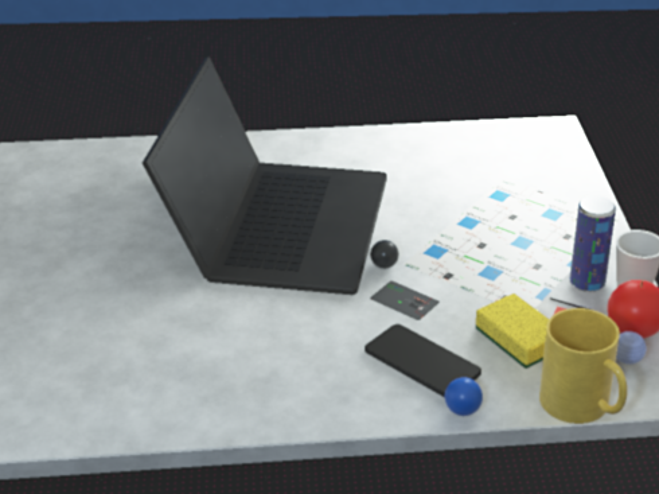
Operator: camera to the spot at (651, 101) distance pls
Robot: 368 cm
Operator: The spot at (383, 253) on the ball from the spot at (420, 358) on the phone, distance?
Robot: 21 cm
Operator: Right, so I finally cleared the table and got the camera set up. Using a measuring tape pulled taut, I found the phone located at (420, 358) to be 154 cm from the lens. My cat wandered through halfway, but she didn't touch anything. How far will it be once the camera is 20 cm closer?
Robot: 134 cm
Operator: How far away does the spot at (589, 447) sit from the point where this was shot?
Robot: 244 cm
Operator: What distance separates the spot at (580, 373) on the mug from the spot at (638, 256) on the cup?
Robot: 27 cm
